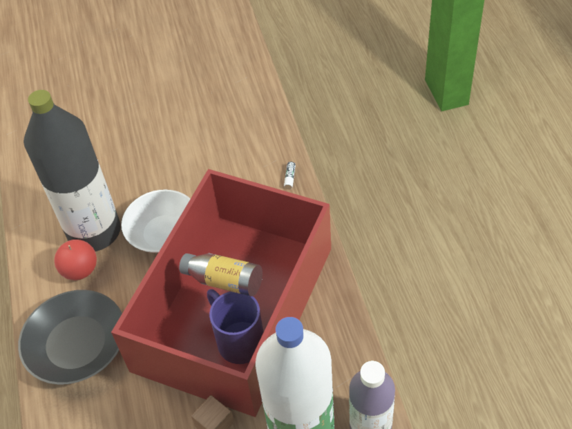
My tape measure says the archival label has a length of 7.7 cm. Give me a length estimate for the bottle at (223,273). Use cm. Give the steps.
Depth ≈ 122.8 cm
Edges: (180, 262), (260, 282)
Apparent size = √((260 - 180)² + (282 - 262)²) = 82 px
Focal length ≈ 870 px
True size = depth × apparent size / focal length = 122.8 × 82 / 870 = 11.6 cm
